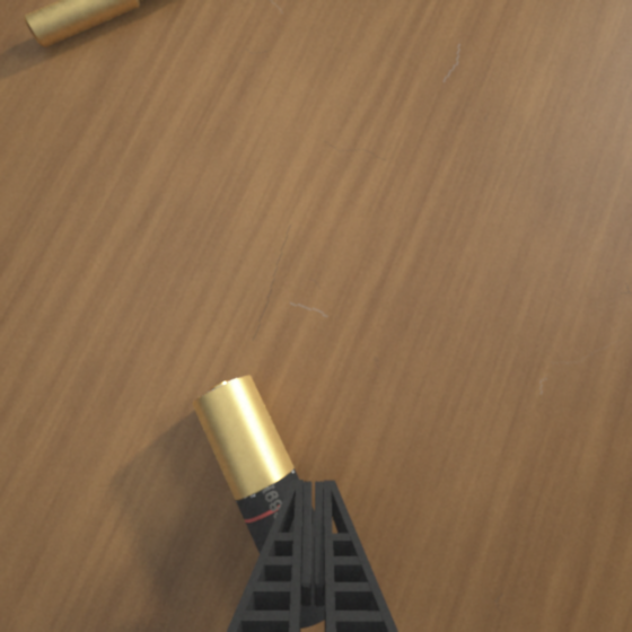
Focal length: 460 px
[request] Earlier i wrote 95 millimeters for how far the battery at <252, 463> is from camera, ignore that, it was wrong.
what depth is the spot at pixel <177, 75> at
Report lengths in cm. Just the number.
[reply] 16.1
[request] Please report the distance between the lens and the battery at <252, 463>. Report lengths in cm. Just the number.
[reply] 12.1
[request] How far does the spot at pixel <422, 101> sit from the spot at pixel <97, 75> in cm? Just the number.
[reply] 11.4
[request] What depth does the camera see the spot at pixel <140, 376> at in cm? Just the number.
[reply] 14.3
